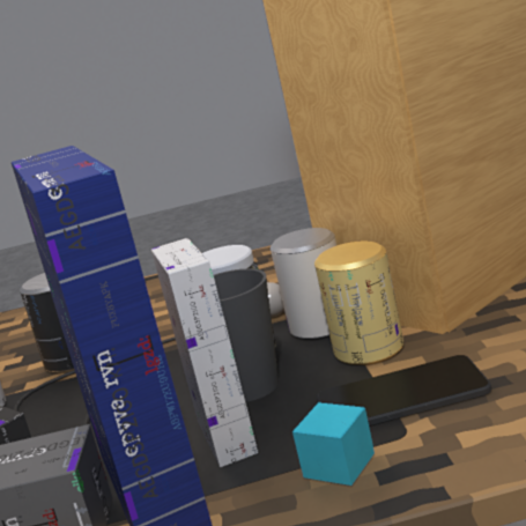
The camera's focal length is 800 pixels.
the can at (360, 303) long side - 0.123 metres
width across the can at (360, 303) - 0.072 metres
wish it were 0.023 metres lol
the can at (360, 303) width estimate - 0.072 metres
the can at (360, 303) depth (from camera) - 0.789 metres
